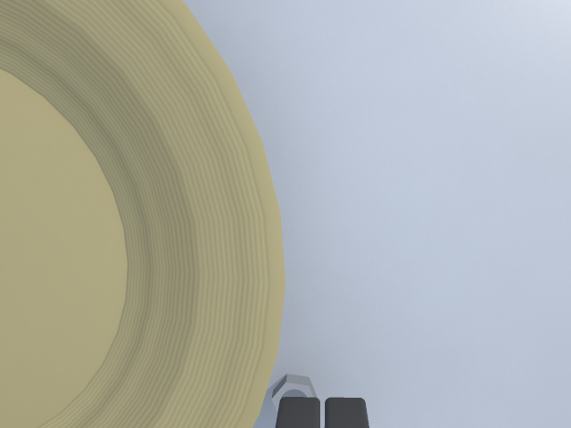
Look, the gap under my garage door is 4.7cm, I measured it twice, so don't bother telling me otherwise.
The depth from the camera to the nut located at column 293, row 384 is 13.8cm.
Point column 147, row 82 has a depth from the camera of 12.1cm.
